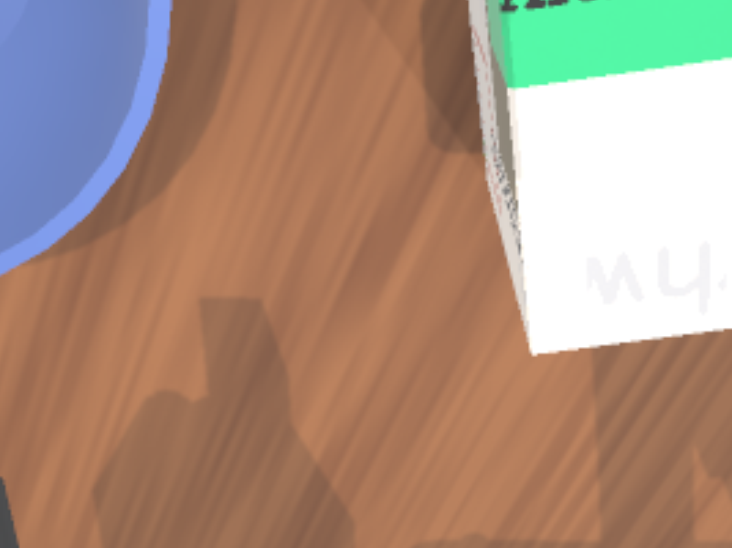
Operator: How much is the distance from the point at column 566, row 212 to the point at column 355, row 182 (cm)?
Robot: 6.9 centimeters
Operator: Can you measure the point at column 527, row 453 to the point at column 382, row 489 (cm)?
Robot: 3.3 centimeters
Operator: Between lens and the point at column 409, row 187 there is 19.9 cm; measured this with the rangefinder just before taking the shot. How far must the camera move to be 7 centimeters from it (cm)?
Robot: 12.9 centimeters
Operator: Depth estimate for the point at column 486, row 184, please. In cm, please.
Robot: 19.9 centimeters
